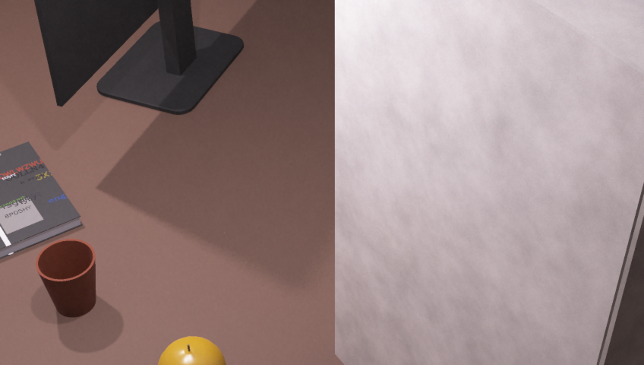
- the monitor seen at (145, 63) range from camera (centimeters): 170.1
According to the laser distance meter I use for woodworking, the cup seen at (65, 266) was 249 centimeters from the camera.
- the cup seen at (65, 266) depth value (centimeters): 249
